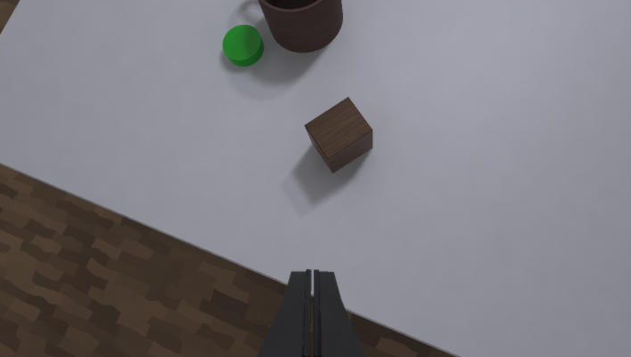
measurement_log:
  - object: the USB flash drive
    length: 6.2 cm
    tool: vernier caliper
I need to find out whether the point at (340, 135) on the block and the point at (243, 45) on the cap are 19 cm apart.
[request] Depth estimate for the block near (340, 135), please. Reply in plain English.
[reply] The block near (340, 135) is at a depth of 38 cm.
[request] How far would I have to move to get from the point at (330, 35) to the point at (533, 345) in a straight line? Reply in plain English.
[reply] Between the point at (330, 35) and the point at (533, 345), the distance is 38.5 cm.
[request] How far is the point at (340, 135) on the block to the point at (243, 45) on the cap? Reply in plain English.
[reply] The segment joining the point at (340, 135) on the block and the point at (243, 45) on the cap has a length of 18.4 cm.
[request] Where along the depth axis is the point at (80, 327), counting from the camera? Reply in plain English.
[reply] Along the camera's viewing axis, the point at (80, 327) is 137.9 cm out.
